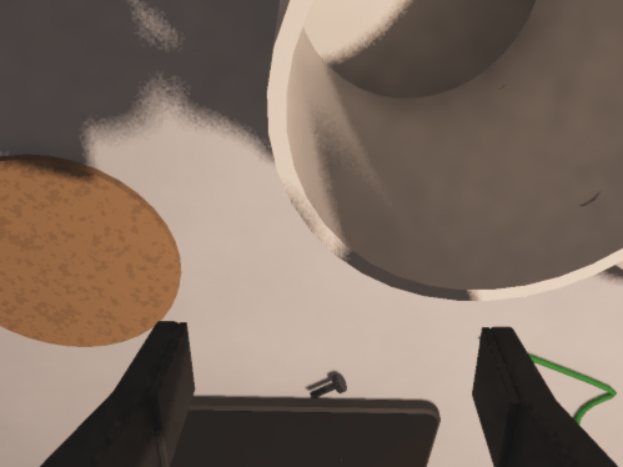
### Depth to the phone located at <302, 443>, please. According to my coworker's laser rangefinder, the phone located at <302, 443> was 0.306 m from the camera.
0.306 m

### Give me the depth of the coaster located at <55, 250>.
0.231 m

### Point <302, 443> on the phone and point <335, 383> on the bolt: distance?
0.051 m

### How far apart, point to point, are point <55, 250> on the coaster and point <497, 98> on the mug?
0.179 m

